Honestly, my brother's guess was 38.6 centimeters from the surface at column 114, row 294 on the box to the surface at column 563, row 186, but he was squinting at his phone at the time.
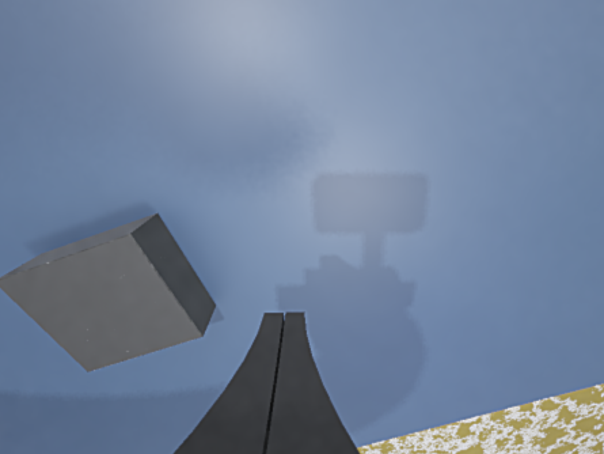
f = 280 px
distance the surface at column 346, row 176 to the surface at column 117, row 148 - 16.3 centimeters
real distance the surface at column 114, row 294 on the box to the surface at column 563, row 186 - 35.6 centimeters
